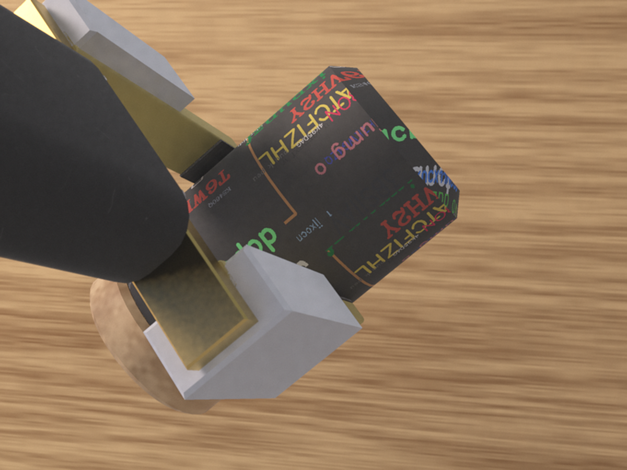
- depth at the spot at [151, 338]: 6.9in
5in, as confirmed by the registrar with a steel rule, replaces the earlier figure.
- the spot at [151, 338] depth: 5in
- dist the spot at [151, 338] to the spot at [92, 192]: 1.3in
